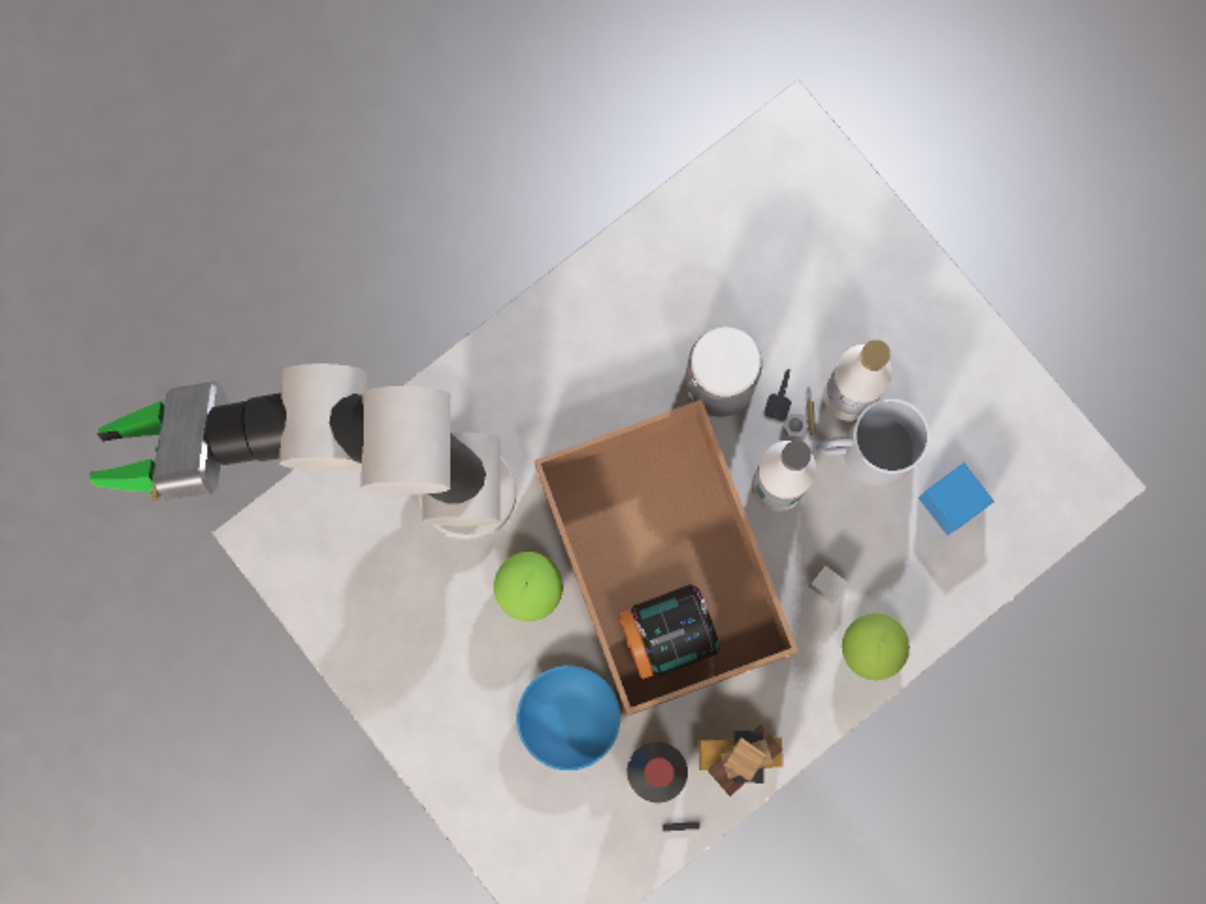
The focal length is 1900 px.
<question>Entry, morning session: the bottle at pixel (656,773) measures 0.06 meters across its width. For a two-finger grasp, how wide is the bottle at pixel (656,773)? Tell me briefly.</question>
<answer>You said it's 0.06 meters.</answer>
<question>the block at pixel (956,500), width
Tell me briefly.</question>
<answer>0.06 meters</answer>
